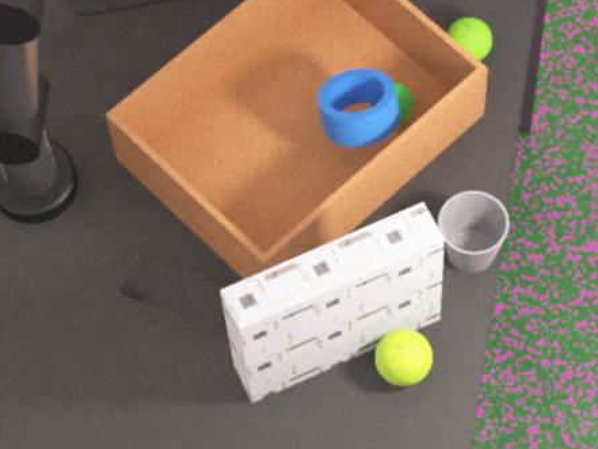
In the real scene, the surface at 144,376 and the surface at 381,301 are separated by 33 centimeters, point to point.
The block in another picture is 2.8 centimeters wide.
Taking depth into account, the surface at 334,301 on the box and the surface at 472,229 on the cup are 32 centimeters apart.
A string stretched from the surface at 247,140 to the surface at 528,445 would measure 83 centimeters.
